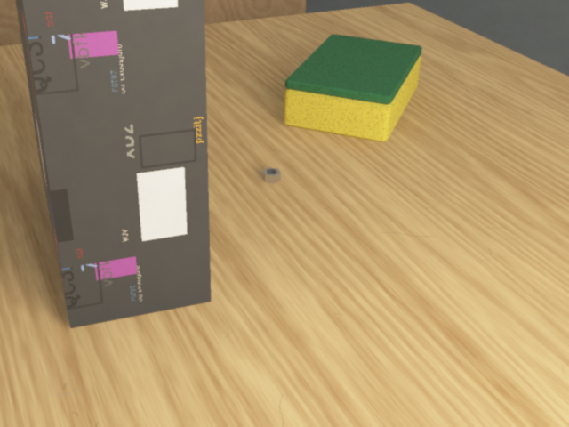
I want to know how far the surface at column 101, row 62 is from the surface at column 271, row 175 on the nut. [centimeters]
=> It's about 17.8 centimeters.
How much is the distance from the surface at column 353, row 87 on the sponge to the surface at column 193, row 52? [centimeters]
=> Around 21.8 centimeters.
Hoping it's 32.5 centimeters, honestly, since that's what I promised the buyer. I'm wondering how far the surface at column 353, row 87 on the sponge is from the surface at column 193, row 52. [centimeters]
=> The distance is about 21.8 centimeters.
